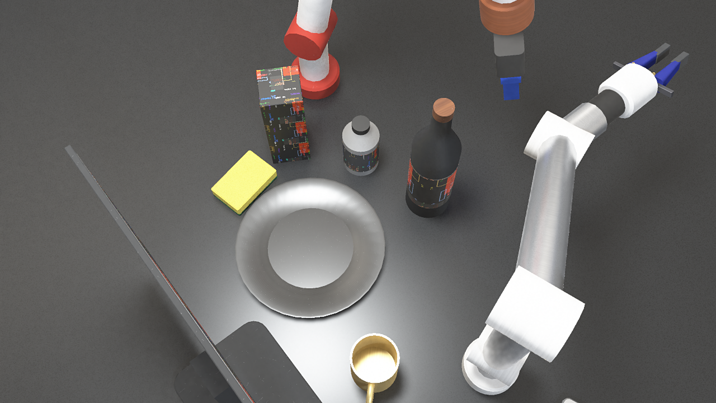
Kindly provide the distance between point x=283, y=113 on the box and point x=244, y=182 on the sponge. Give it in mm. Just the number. 167
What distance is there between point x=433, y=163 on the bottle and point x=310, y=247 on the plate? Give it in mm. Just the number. 280
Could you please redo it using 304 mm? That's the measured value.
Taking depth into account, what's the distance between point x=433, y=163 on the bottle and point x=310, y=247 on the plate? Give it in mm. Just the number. 304
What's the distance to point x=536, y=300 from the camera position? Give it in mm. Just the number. 772
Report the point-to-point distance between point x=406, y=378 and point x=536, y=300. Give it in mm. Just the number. 565
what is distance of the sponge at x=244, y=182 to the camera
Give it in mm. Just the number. 1413
